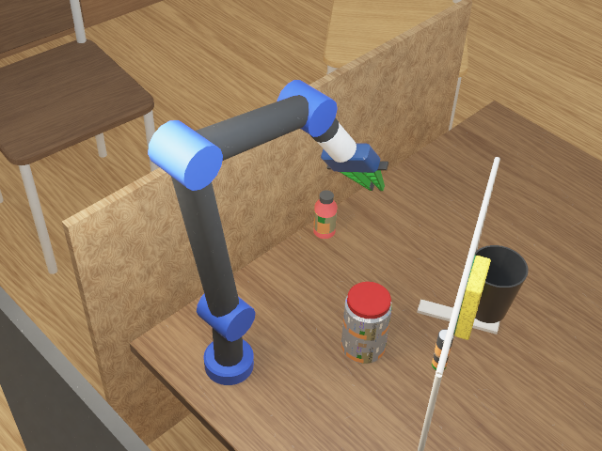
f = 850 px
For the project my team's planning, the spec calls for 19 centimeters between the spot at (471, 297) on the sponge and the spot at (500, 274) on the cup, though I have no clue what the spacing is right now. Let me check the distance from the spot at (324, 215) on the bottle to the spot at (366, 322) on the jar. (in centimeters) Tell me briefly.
Close to 34 centimeters.
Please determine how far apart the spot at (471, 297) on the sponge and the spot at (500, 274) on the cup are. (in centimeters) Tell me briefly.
18 centimeters
